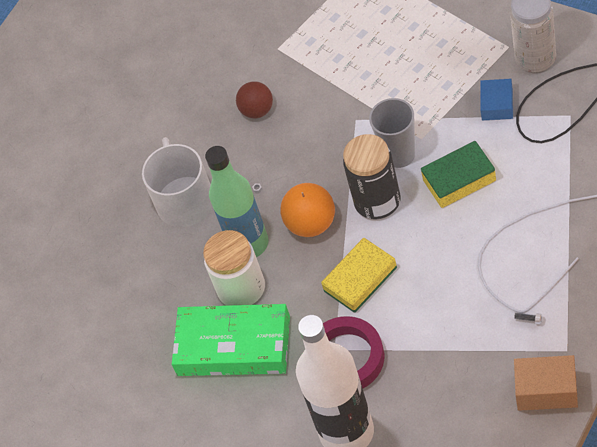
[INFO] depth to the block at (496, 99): 9 ft
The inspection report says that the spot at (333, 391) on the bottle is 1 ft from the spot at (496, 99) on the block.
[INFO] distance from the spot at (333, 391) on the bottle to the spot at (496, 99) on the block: 1 ft
